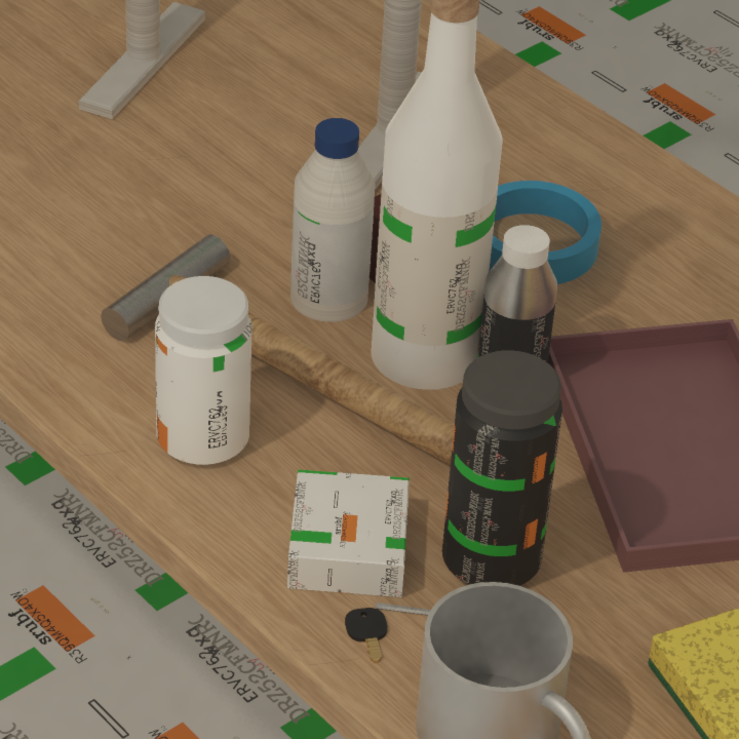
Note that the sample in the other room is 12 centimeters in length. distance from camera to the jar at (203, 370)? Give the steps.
Physical size ≈ 12.7 cm
Edge pixels: (203, 276), (203, 464)
Apparent size = 464 − 276 = 188 px
Focal length ≈ 2430 px
Depth = focal length × physical size ÷ apparent size = 2430 × 12.7 ÷ 188 = 164.2 cm
